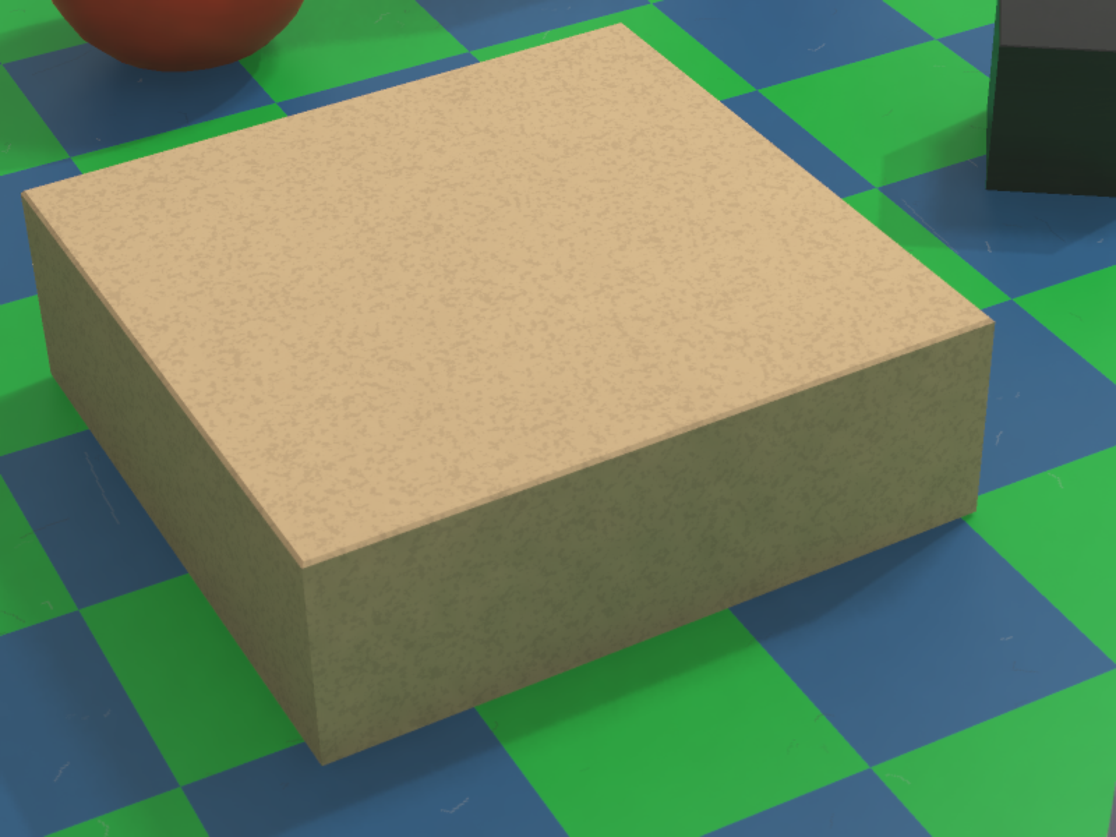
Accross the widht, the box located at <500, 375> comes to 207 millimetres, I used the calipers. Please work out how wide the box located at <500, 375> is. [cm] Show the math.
Actual size = 20.7 cm (from the question)
Answer: 20.7 cm
